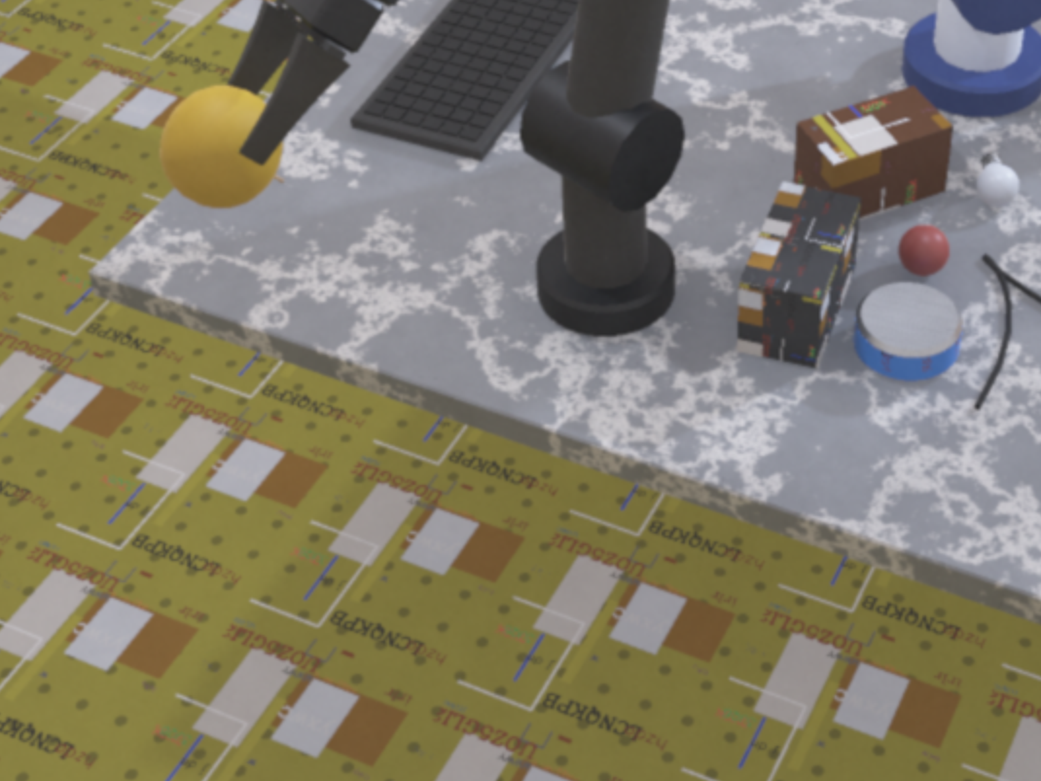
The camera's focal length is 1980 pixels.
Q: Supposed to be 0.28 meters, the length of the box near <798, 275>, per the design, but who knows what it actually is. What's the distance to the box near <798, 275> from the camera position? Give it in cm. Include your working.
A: Real span ~ 14.5 cm
Edge pixels: (769, 357), (825, 190)
Apparent span = sqrt((825 - 769)**2 + (357 - 190)**2) = 176 px
Depth = focal length * real span / apparent span = 1980 * 14.5 / 176 = 163.1 cm
